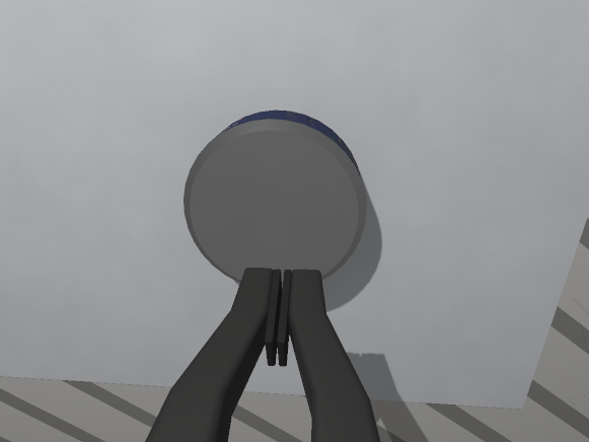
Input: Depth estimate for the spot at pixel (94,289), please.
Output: 0.254 meters
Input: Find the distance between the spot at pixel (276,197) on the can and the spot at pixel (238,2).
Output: 0.089 meters
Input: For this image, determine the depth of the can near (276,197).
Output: 0.188 meters
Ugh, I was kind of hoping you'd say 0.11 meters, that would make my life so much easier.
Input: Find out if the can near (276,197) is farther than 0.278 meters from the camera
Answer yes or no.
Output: no
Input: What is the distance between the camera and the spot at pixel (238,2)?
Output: 0.19 meters
